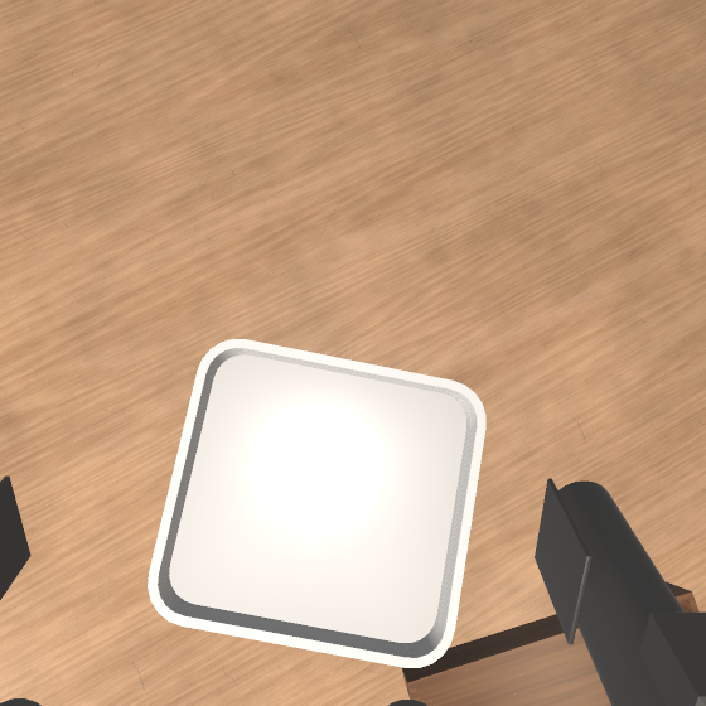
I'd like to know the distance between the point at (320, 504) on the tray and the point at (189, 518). ~7.7 centimeters
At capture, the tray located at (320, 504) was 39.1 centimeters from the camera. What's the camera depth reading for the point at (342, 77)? The camera is 44.5 centimeters from the point at (342, 77).
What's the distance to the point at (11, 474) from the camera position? It's 38.6 centimeters away.
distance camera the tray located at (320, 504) 39.1 centimeters.
